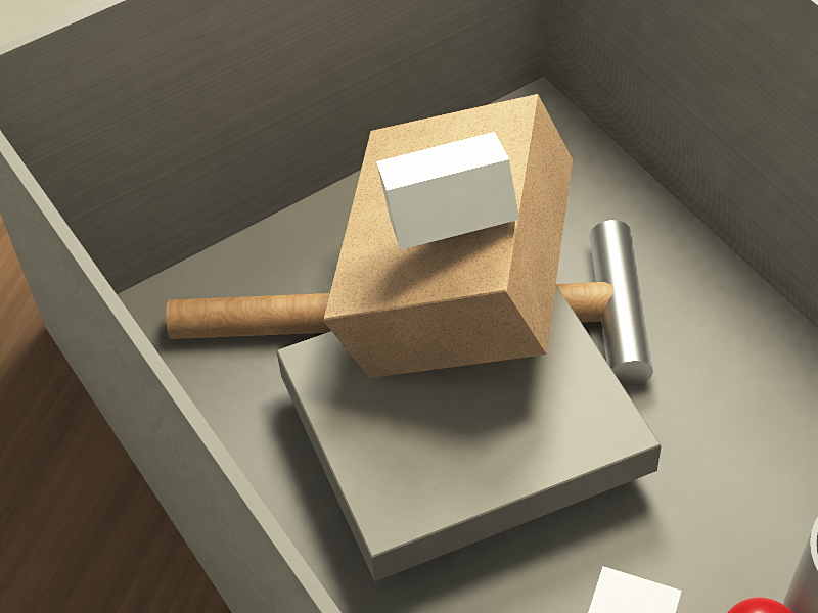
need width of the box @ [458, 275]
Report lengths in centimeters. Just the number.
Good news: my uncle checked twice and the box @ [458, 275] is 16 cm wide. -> 16
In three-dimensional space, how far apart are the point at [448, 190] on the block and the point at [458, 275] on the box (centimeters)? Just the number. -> 6.3
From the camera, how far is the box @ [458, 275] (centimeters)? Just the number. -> 98.5
